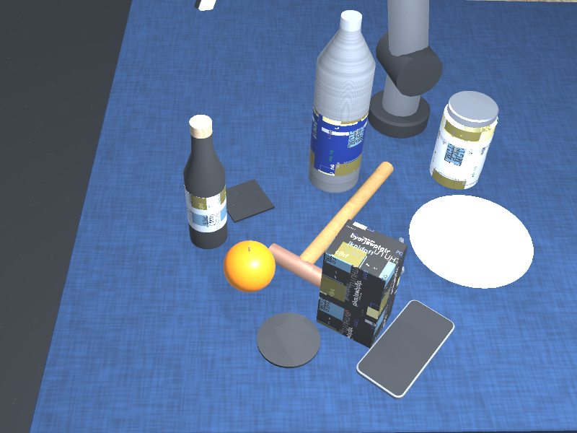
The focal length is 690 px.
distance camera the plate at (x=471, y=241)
111 cm
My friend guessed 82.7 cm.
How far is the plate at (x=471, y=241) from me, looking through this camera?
111 cm
